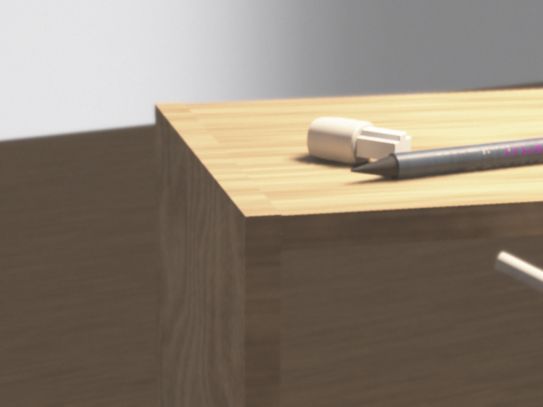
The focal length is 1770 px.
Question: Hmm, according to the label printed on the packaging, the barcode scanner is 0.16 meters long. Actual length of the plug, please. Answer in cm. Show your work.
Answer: Distance from the camera ~ 60.5 cm
Edge pixels: (307, 135), (410, 150)
Apparent size = sqrt((410 - 307)**2 + (150 - 135)**2) = 104 px
Physical size = distance from the camera * apparent size / focal length = 60.5 * 104 / 1770 = 3.6 cm
